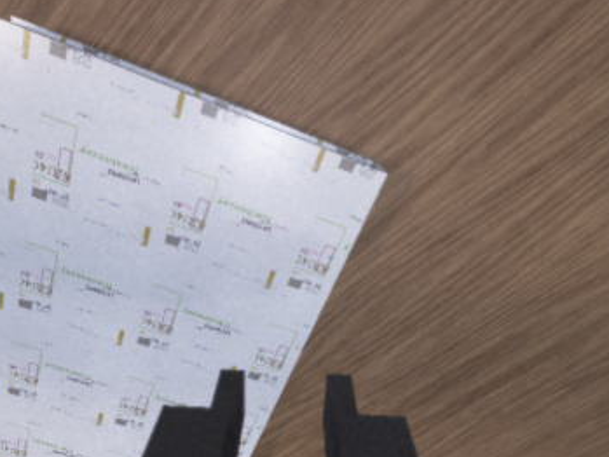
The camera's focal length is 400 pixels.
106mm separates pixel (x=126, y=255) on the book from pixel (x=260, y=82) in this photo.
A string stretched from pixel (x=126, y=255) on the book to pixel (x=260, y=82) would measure 106mm.
